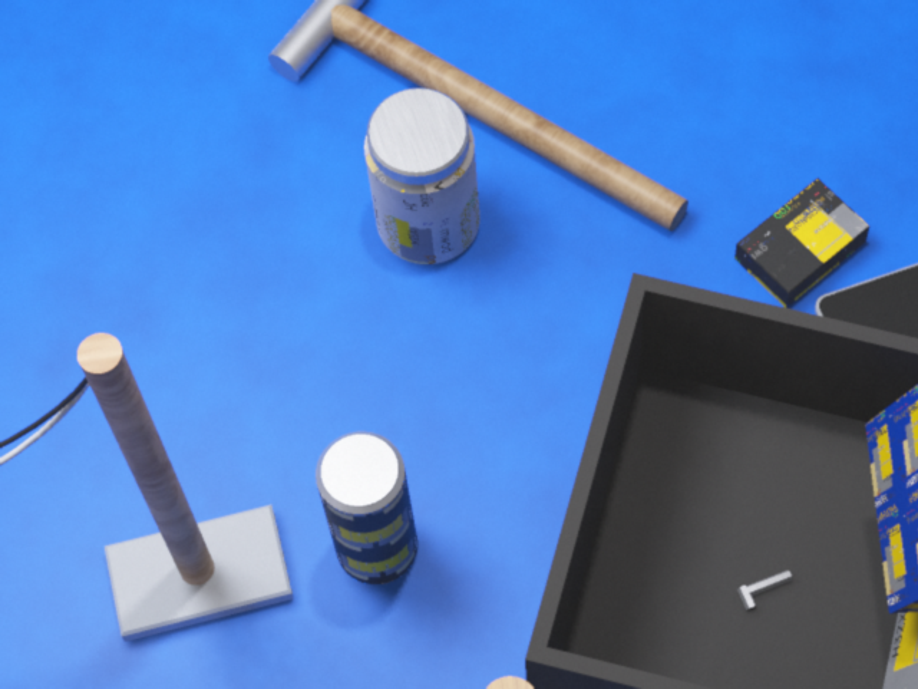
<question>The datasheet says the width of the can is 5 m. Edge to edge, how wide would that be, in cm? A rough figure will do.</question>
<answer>I think there's been a mix-up: it looks like 5 cm, not 5 m.</answer>
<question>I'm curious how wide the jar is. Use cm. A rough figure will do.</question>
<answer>7 cm.</answer>
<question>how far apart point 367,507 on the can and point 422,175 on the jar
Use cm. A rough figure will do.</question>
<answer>23 cm.</answer>
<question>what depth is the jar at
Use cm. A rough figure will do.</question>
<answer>141 cm.</answer>
